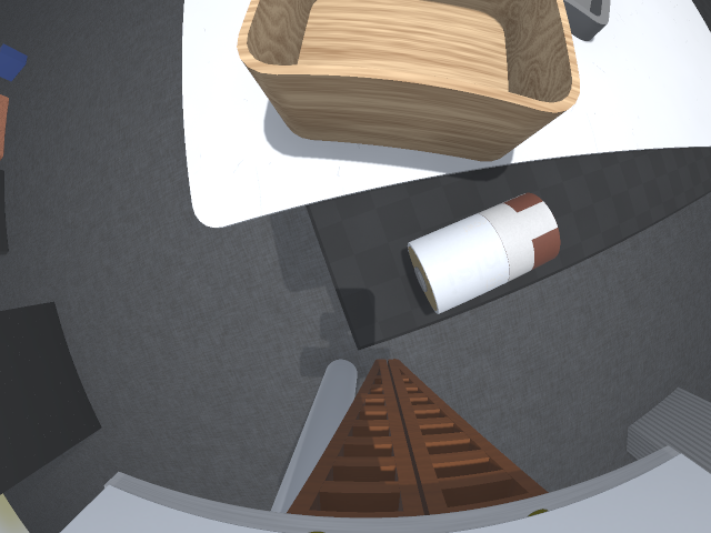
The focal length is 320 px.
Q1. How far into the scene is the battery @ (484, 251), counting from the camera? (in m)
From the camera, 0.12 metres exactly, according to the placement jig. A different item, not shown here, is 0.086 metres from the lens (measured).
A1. 0.12 metres.

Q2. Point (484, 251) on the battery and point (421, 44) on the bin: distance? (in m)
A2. ~0.119 metres.

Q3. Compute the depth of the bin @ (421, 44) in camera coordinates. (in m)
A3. ~0.143 metres.

